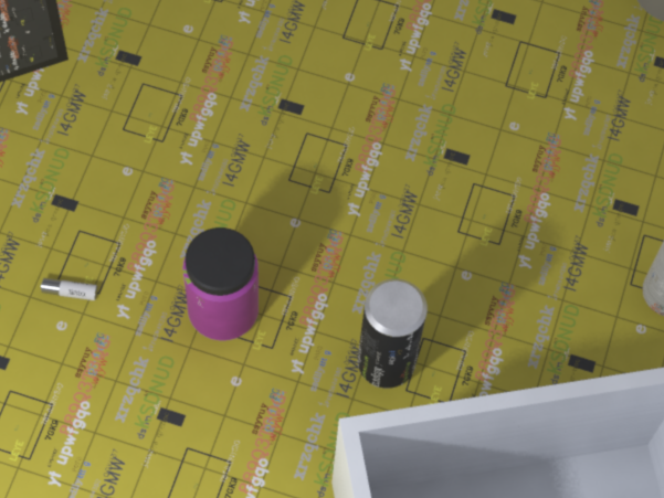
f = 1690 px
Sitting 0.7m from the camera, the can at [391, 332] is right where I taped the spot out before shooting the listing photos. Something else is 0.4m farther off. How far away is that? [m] 1.1m.
